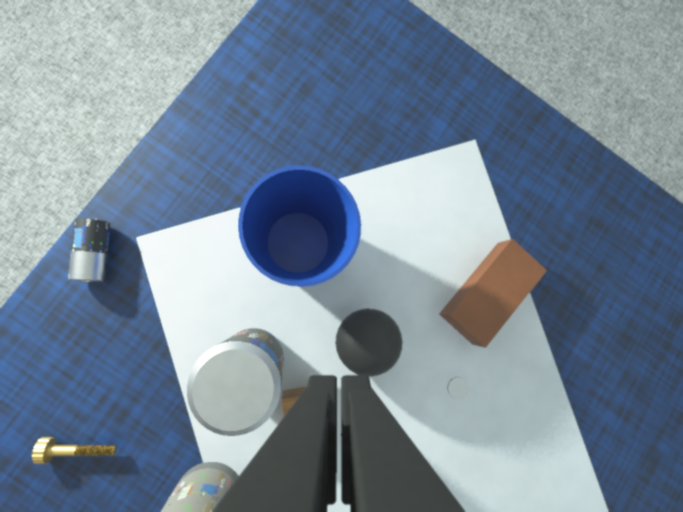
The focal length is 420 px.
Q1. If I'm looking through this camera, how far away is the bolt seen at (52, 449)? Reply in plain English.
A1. Roughly 33 centimetres from the viewpoint.

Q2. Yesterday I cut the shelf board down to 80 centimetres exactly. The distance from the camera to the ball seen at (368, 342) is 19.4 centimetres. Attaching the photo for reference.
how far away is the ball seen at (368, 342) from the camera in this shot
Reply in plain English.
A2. 19.4 centimetres, as you mentioned.

